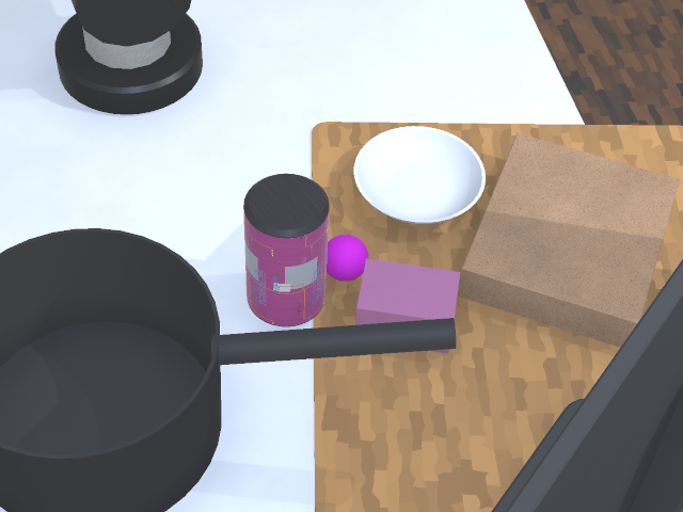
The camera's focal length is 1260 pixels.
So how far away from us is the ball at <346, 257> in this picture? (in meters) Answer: Roughly 1.05 m.
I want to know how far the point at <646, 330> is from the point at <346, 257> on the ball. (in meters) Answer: Roughly 0.58 m.
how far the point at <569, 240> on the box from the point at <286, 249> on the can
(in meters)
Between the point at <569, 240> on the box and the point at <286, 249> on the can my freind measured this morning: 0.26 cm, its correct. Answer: I think there's been a mix-up: it looks like 0.26 m, not 0.26 cm.
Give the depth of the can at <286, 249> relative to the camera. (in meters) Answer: Roughly 0.96 m.
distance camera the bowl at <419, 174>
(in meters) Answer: Roughly 1.15 m.
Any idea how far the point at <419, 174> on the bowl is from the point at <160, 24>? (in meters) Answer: Roughly 0.27 m.
